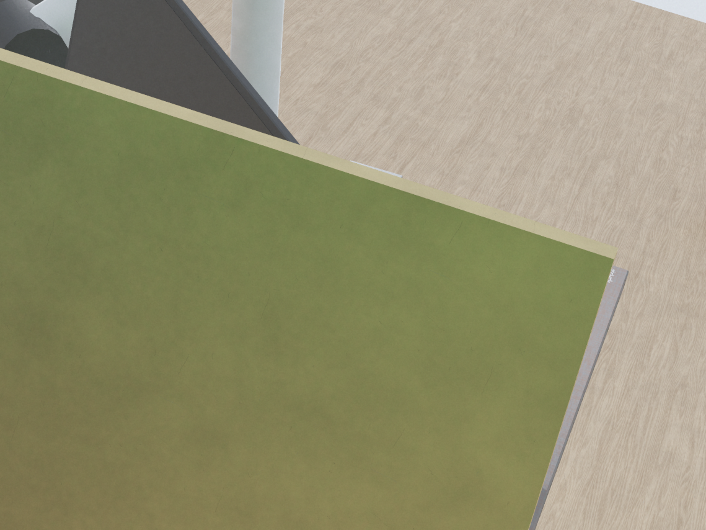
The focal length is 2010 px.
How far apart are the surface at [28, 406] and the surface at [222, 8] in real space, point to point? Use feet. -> Roughly 14 ft.
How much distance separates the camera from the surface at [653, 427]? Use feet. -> Around 13 ft.
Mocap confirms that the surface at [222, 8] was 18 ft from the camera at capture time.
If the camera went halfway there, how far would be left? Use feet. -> That comes to 9 ft.
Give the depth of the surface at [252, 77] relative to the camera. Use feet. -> The depth is 8 ft.
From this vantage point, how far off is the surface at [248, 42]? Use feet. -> 8 ft from the camera.
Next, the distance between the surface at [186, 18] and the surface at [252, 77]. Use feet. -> Straight line: 2 ft.
